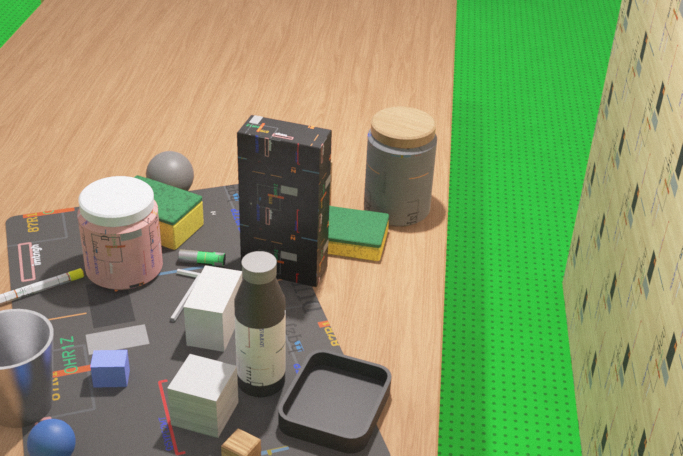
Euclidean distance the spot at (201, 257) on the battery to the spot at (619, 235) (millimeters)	818
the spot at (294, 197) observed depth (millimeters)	995
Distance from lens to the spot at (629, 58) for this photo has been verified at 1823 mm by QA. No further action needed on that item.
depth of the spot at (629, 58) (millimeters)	1823
